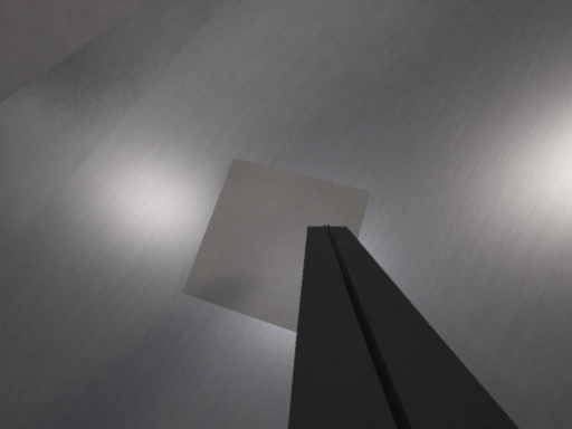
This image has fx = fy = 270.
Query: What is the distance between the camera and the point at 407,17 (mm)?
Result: 195 mm
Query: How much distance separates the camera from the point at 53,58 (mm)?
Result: 439 mm
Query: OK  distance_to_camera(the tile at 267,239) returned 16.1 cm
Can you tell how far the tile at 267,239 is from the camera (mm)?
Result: 161 mm
